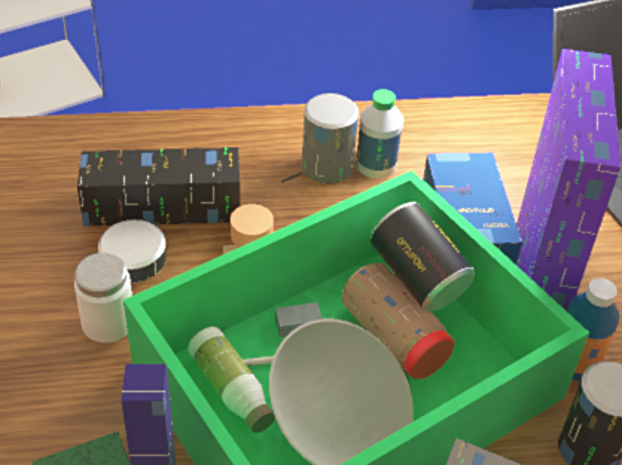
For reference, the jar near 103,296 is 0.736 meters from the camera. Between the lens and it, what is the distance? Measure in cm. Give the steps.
Depth ≈ 73.6 cm (given)
No estimate is needed, so the answer is 73.6 cm.
